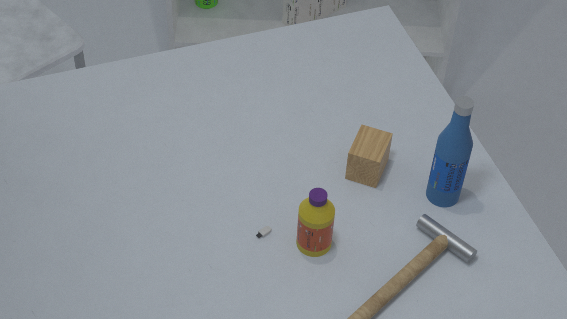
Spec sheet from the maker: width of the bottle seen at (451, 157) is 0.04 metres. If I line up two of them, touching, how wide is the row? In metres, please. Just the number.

0.08

